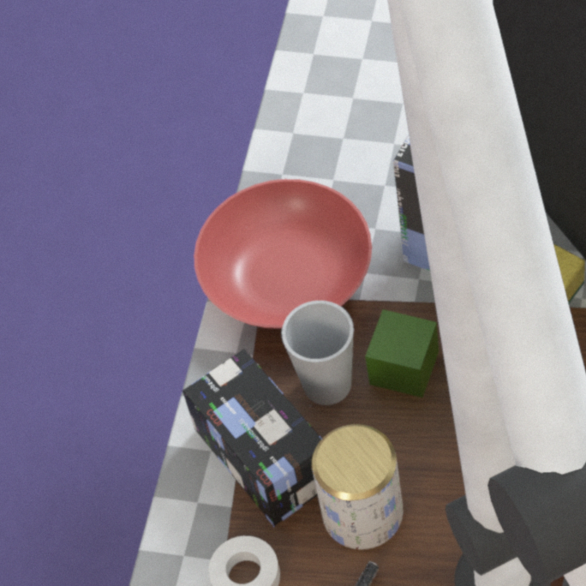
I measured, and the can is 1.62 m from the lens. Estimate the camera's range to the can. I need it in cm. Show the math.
Distance = 162.0 cm, as given
So the depth is 162.0 cm.
